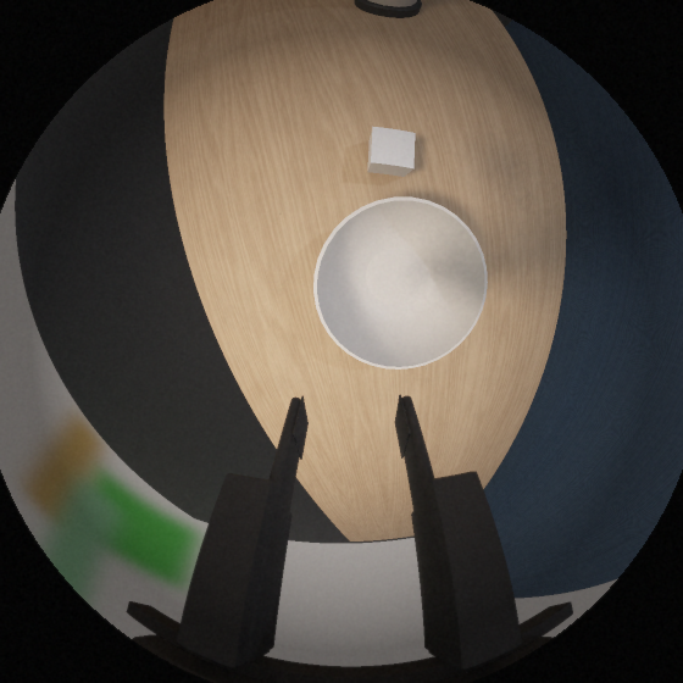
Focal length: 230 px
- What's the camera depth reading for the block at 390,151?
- 14.7cm
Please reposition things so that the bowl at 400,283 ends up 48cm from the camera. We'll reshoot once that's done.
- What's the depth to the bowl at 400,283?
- 24.1cm
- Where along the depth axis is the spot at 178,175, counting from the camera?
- 17.7cm
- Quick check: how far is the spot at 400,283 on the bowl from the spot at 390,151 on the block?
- 14.1cm
